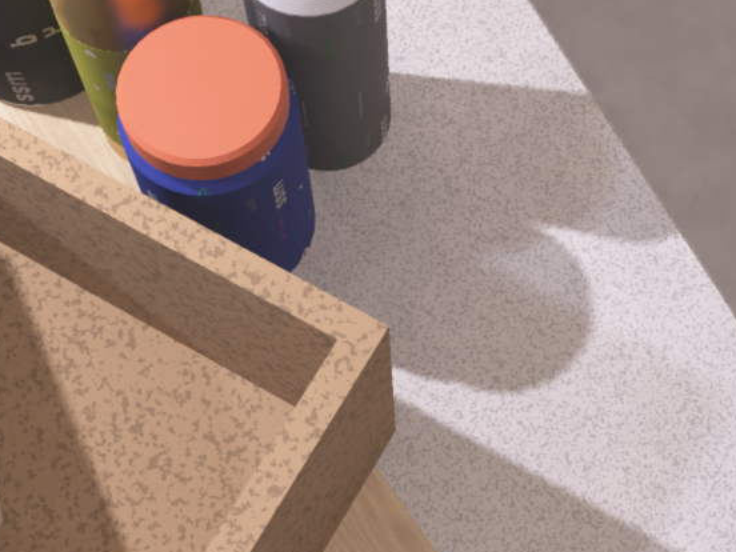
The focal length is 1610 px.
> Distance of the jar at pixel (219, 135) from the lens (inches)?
21.9 inches
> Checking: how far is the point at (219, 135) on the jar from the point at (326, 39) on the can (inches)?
2.3 inches
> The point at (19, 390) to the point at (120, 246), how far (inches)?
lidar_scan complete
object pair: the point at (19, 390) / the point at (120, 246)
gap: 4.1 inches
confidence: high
4.1 inches
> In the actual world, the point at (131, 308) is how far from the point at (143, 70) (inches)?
4.6 inches
